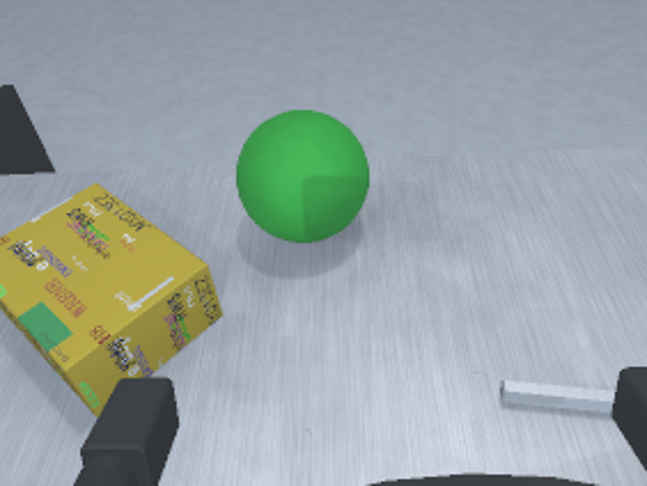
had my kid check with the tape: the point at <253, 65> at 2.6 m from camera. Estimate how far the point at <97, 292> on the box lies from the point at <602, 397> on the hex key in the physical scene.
about 0.225 m
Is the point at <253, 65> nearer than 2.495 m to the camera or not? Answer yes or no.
no
